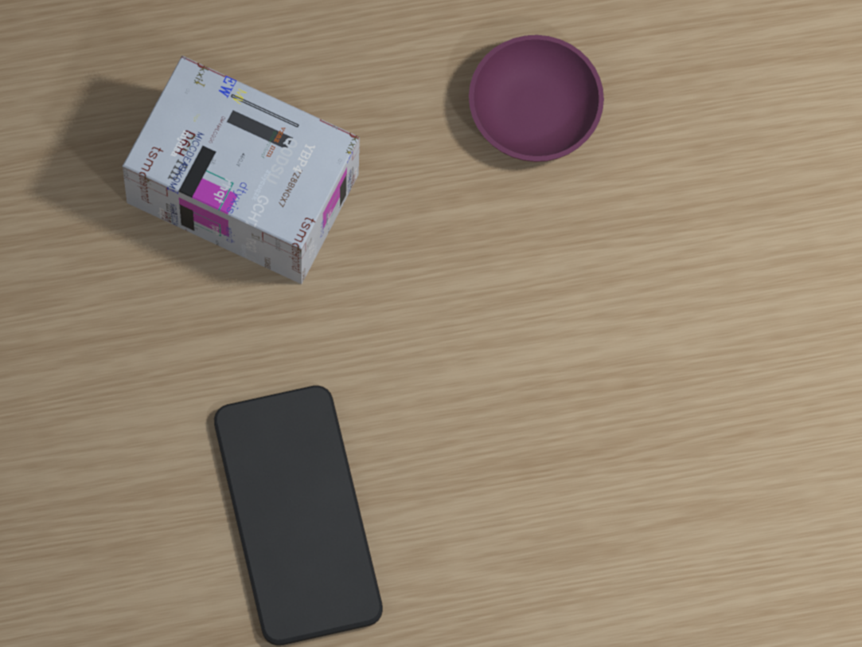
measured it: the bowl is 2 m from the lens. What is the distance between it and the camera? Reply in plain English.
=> The camera depth at the bowl is 2 m.
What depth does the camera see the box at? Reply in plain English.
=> The distance between the lens and the box is 1.94 m.
